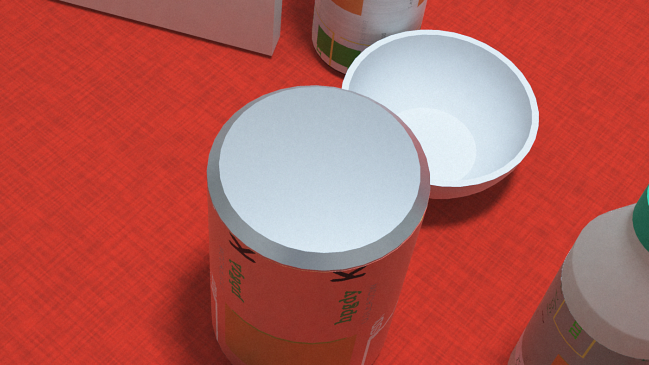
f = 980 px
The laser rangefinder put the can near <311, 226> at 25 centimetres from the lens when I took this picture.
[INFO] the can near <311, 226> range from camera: 25 centimetres.
